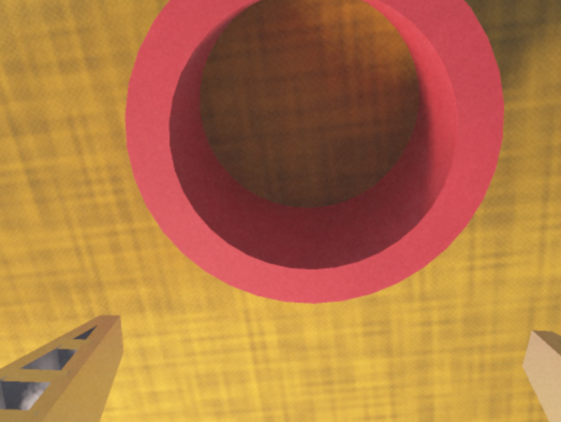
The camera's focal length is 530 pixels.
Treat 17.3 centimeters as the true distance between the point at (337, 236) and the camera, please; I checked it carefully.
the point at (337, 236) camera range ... 17.3 centimeters
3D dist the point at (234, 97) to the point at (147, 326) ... 10.4 centimeters
